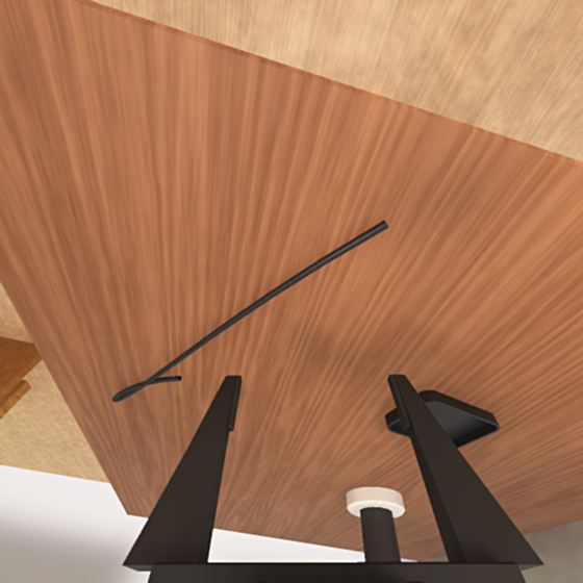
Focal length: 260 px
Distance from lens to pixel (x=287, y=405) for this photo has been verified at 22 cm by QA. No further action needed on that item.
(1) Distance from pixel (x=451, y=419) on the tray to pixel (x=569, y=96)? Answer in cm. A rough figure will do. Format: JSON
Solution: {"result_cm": 86}
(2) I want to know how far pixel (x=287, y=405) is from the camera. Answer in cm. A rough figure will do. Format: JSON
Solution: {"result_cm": 22}
